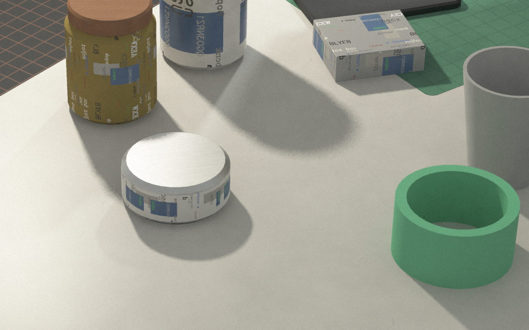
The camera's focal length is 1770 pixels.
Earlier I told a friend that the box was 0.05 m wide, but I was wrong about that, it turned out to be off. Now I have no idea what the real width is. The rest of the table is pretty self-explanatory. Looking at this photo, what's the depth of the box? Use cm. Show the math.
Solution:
Physical size ~ 9.2 cm
Edge pixels: (317, 51), (420, 39)
Size in pixels = sqrt((420 - 317)**2 + (51 - 39)**2) = 104 px
Depth = focal length * physical size / size in pixels = 1770 * 9.2 / 104 = 156.6 cm
